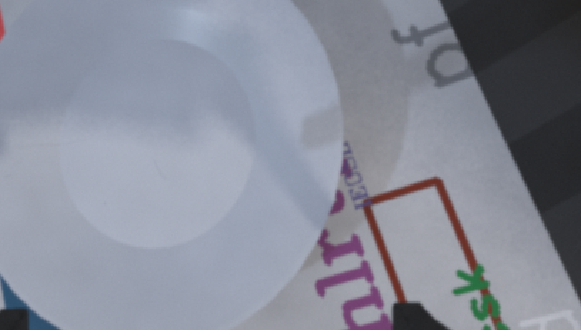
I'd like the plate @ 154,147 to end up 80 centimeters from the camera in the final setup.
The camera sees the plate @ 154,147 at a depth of 22 centimeters.
